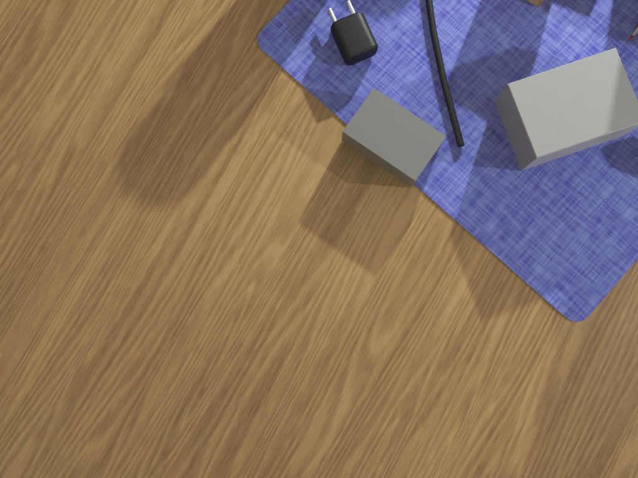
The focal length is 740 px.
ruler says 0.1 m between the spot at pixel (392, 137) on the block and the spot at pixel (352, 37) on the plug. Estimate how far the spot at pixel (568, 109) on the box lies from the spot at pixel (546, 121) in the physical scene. 0.02 m
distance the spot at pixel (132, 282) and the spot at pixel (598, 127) 0.43 m
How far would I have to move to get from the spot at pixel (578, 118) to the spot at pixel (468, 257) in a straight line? 0.15 m
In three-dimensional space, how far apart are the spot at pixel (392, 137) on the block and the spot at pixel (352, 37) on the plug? 0.1 m
